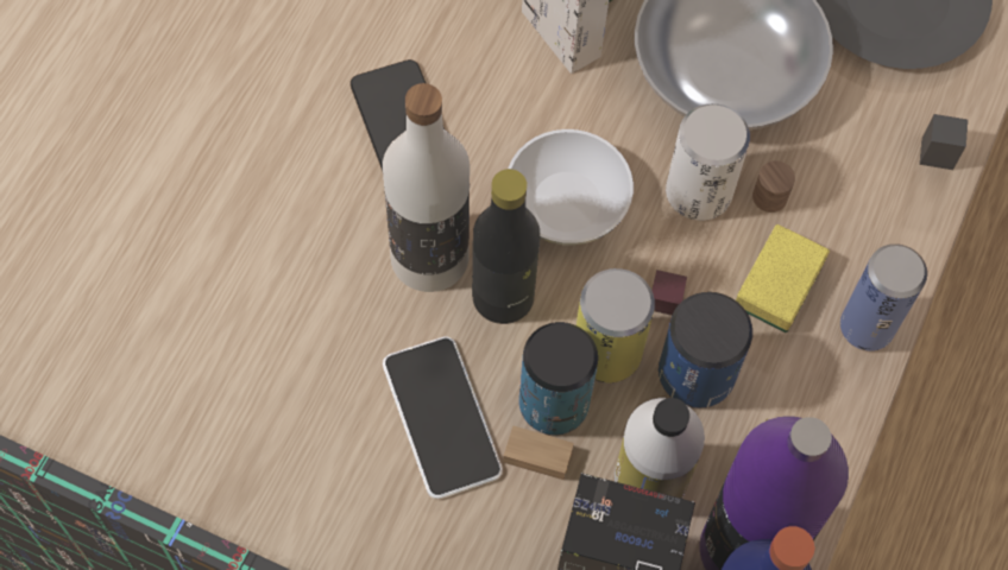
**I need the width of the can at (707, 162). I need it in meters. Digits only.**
0.06

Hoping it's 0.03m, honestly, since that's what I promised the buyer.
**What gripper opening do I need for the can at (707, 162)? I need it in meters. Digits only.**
0.06

